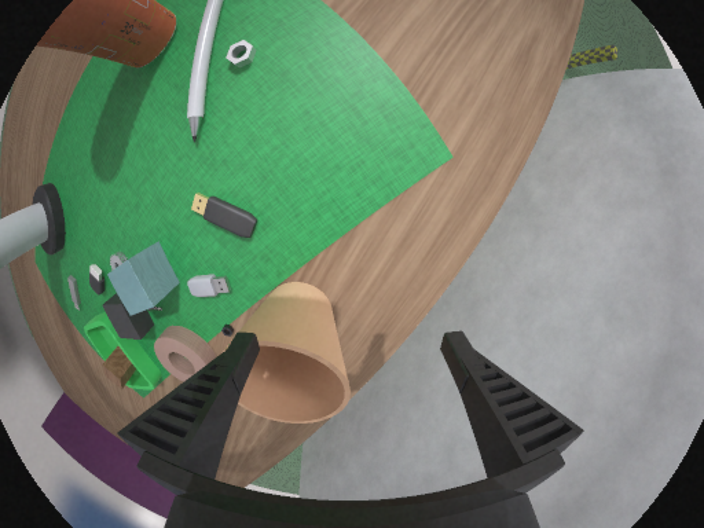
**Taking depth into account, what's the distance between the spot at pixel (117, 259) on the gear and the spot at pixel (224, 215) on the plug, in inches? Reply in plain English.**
The distance is about 5.3 in.

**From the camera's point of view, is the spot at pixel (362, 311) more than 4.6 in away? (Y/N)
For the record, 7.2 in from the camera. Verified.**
Y.

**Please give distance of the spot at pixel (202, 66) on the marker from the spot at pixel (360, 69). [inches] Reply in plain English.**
4 in

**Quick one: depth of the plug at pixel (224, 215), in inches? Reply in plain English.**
It's 5.4 in away.

